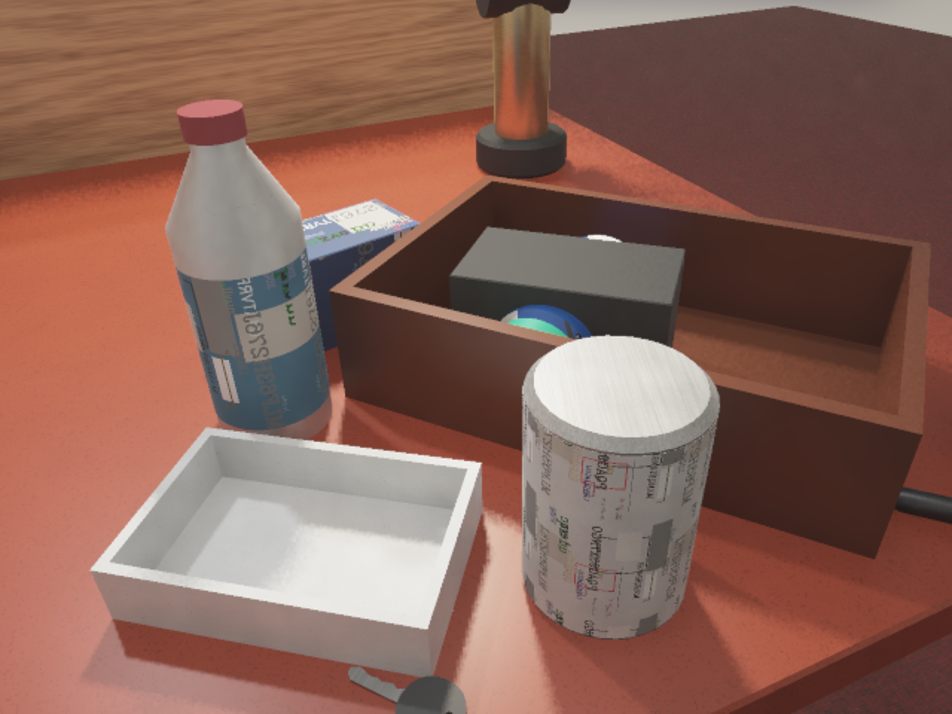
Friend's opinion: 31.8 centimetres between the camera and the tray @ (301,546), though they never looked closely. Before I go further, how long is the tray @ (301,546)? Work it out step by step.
Depth ~ 34.3 cm
Opposite edges: (138, 511), (463, 572)
Size in the image = sqrt((463 - 138)**2 + (572 - 511)**2) = 331 px
Focal length ~ 760 px
Actual size = depth * size in the image / focal length = 34.3 * 331 / 760 = 14.9 cm
